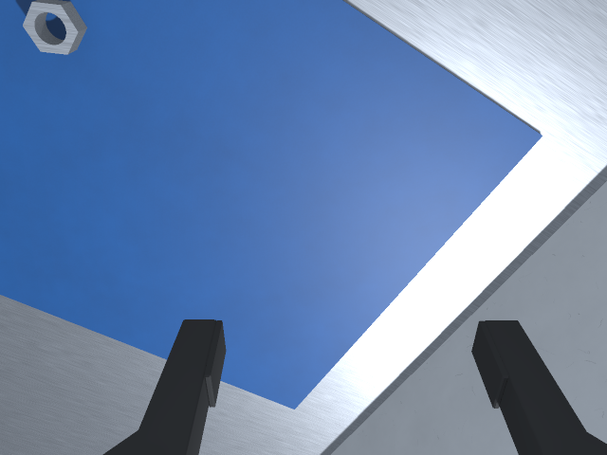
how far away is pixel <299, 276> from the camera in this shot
371 mm

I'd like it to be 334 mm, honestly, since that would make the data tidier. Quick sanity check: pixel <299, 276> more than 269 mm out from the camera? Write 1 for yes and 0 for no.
1

